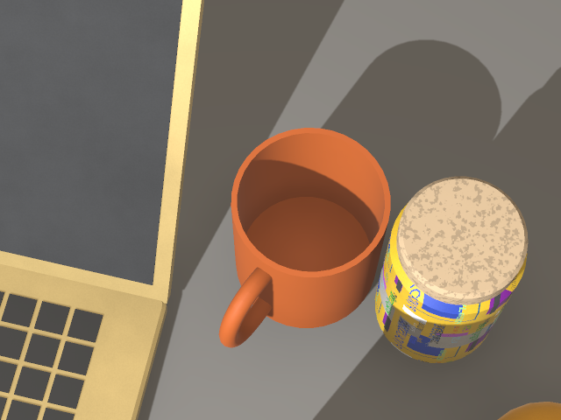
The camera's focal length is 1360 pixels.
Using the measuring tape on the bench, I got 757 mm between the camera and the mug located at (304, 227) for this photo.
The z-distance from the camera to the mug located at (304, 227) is 757 mm.
